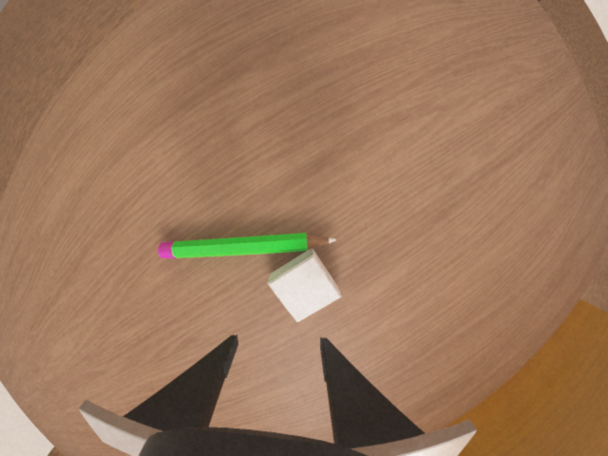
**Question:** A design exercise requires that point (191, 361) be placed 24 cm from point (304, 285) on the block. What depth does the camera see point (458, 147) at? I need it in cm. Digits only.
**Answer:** 14.2

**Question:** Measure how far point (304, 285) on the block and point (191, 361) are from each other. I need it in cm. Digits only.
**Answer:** 12.2

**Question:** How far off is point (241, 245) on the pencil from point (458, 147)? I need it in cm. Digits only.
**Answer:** 15.9

